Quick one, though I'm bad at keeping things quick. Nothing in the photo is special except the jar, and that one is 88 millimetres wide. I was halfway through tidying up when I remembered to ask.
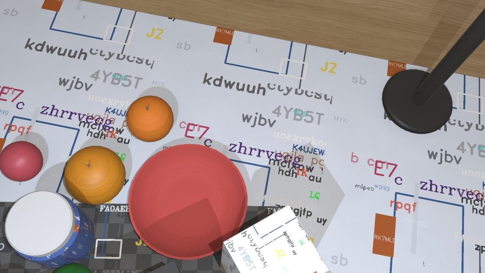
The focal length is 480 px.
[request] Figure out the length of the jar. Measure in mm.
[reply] 125 millimetres
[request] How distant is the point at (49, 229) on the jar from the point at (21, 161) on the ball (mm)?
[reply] 142 millimetres
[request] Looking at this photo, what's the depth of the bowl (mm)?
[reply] 723 millimetres
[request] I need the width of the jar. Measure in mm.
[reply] 88 millimetres
